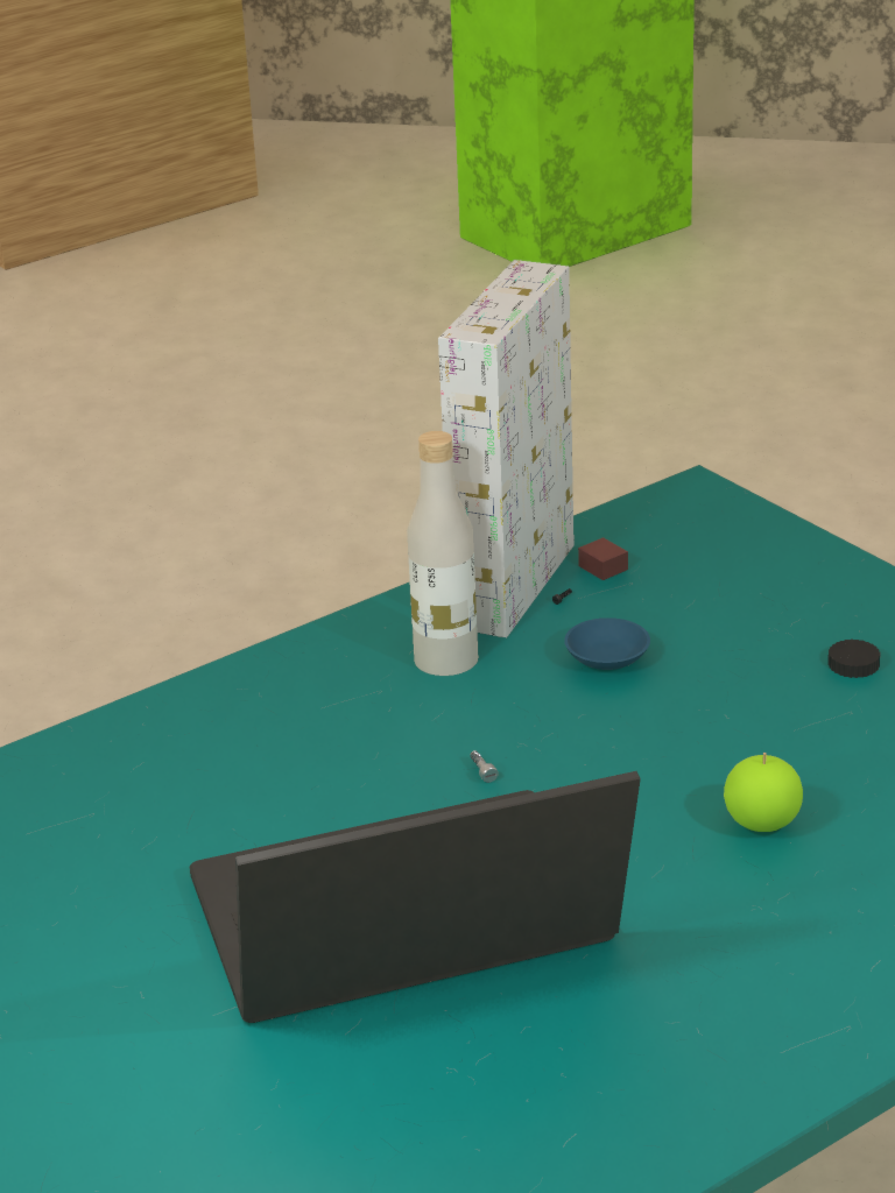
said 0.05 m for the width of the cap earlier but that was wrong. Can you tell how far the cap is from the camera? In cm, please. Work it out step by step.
Real size ≈ 4.6 cm
Opposite edges: (829, 658), (879, 658)
Size in pixels = 879 − 829 = 50 px
Focal length ≈ 2400 px
Depth = focal length × real size / size in pixels = 2400 × 4.6 / 50 = 220.8 cm
